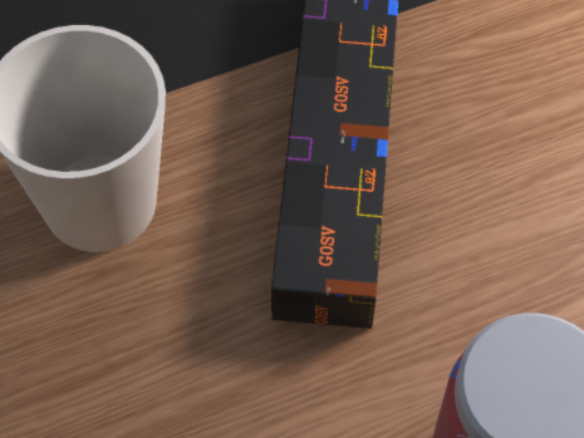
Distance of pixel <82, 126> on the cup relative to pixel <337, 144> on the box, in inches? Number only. 4.8
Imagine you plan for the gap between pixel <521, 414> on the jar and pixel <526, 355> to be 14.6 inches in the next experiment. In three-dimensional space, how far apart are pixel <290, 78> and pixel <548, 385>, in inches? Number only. 10.1
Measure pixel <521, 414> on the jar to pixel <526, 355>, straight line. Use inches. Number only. 0.9
